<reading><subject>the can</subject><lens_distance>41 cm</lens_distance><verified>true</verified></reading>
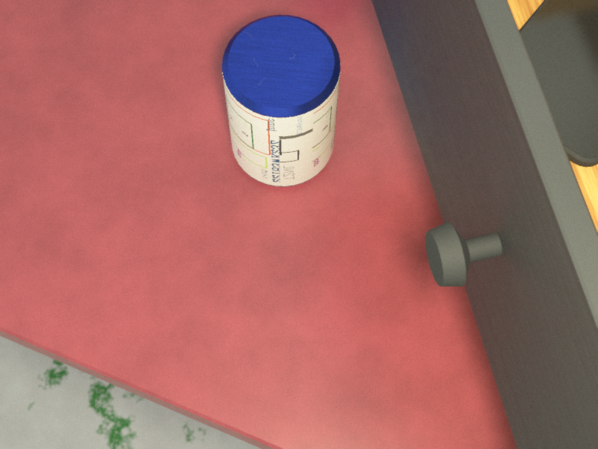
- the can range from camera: 41 cm.
